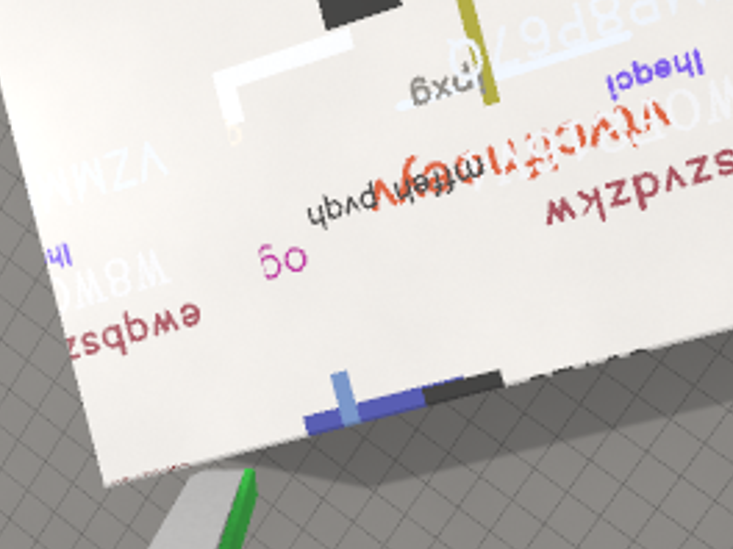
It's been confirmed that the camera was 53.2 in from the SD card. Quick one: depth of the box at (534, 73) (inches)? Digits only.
8.3

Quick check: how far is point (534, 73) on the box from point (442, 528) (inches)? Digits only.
4.6

